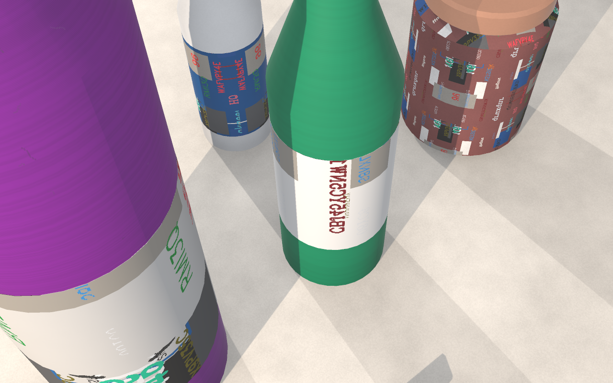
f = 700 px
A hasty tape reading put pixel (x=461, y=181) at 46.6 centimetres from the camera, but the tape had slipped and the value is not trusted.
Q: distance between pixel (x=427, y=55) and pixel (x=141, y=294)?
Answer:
22.4 centimetres or so.
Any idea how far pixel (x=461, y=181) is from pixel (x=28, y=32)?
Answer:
About 32.1 centimetres.
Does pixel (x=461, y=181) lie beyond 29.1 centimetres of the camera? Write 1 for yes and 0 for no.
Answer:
1
